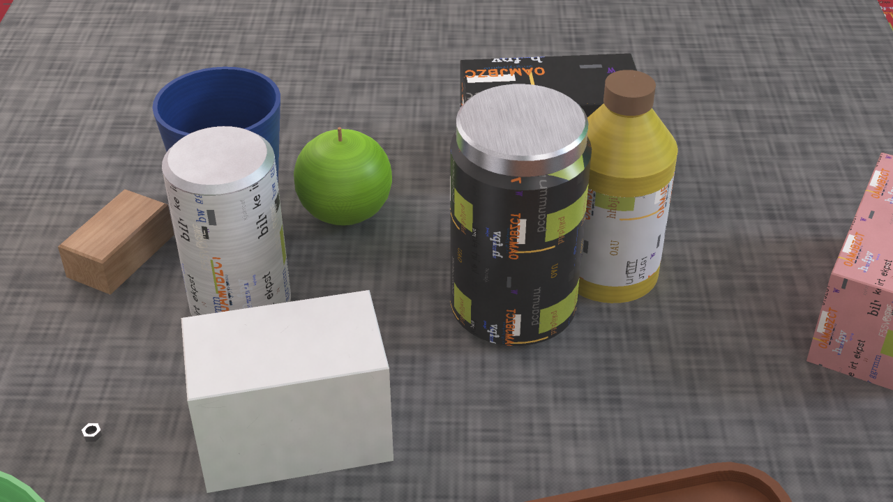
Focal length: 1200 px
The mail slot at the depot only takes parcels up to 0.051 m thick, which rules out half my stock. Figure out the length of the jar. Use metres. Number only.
0.162

